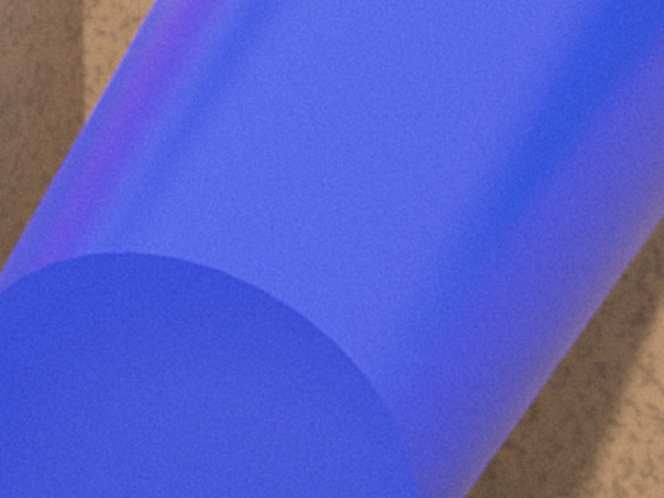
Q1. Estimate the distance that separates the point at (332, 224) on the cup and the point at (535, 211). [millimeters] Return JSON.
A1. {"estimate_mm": 34}

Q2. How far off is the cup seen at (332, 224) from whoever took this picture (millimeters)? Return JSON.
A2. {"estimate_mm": 271}

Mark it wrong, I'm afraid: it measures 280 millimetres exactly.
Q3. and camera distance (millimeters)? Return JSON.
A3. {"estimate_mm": 280}

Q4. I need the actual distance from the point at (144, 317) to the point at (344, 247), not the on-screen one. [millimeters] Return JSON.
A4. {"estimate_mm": 23}

